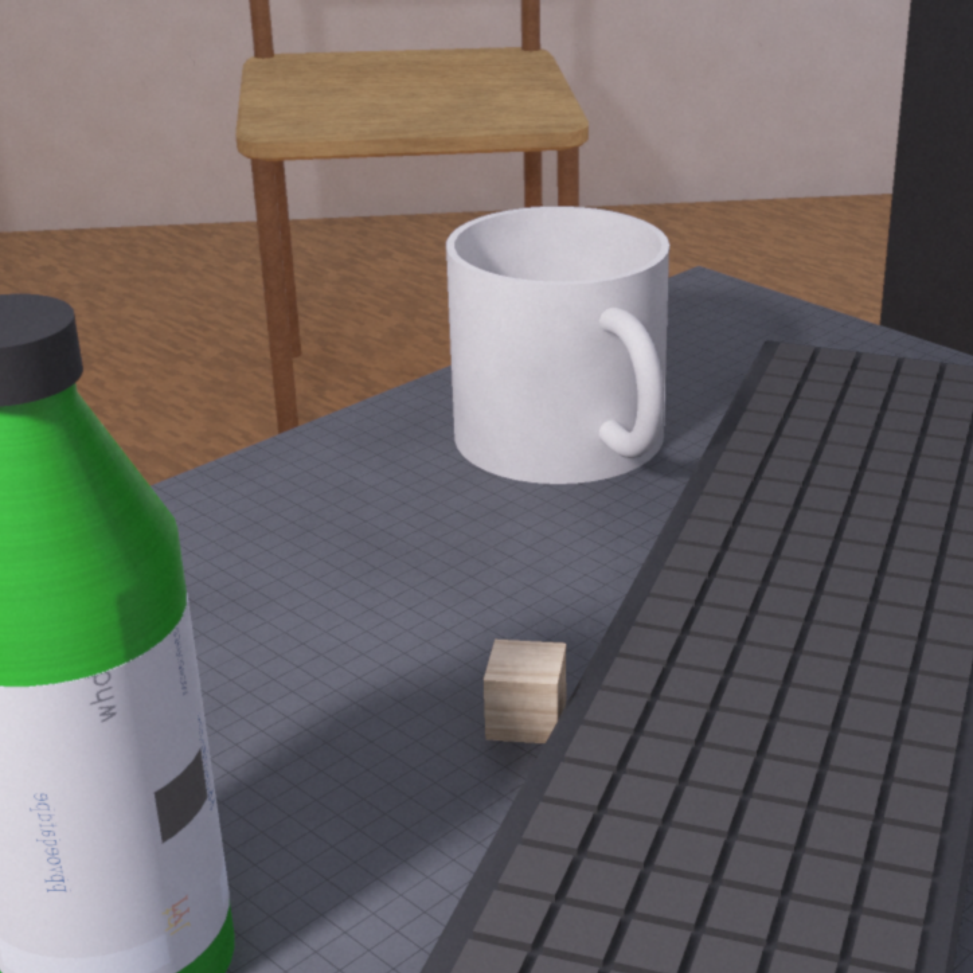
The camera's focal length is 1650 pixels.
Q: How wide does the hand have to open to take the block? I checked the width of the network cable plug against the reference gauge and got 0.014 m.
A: 0.025 m
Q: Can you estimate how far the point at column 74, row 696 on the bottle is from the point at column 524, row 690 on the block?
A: 0.174 m
